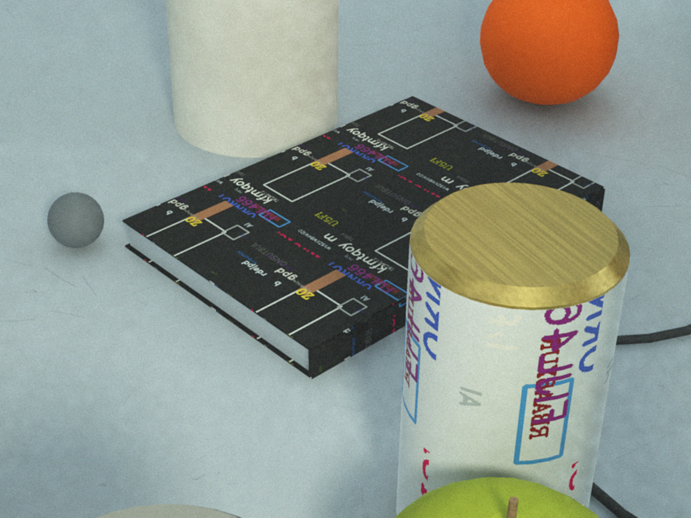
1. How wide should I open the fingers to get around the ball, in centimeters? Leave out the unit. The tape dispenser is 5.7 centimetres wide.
2.5
